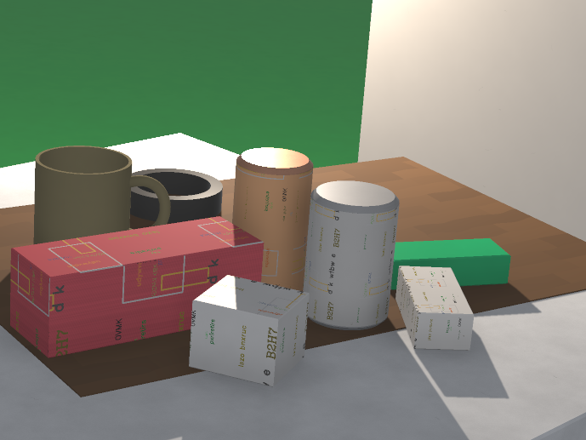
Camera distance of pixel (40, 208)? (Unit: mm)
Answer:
about 1350 mm
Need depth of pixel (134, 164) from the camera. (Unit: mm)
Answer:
about 1653 mm
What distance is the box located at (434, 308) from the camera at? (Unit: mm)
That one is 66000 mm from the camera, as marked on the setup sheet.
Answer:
Roughly 1237 mm. The 66000 mm figure must have the wrong number or unit.
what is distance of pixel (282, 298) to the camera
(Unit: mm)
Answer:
about 1173 mm
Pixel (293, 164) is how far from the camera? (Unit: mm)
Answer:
about 1281 mm
